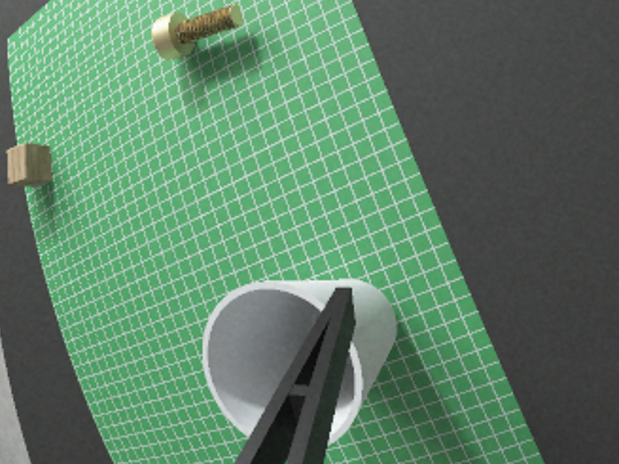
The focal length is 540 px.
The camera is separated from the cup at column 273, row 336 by 11.3 inches.
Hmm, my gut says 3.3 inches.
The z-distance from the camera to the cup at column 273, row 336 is 11.3 inches.
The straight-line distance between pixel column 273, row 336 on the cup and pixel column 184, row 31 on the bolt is 7.9 inches.
